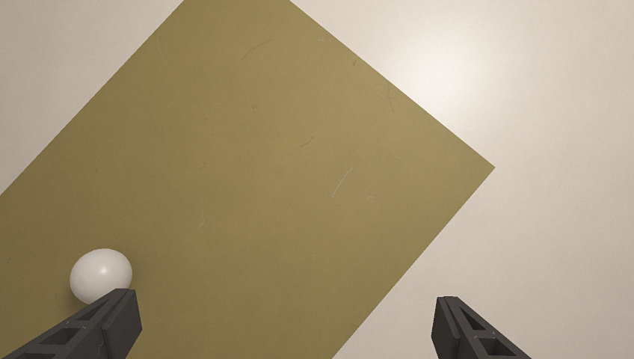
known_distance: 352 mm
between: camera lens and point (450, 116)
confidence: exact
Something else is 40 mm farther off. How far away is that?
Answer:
392 mm
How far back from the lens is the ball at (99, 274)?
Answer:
Around 308 mm
